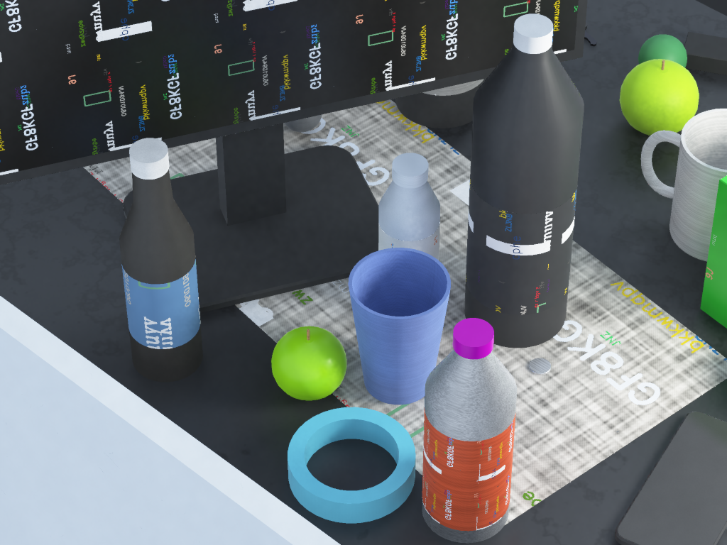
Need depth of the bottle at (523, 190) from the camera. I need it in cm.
roughly 174 cm

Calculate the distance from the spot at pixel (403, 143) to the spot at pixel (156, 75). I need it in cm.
roughly 33 cm

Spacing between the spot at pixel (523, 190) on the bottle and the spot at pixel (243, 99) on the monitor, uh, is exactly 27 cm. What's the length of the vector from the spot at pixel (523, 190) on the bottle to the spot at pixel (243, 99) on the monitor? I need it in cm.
27 cm

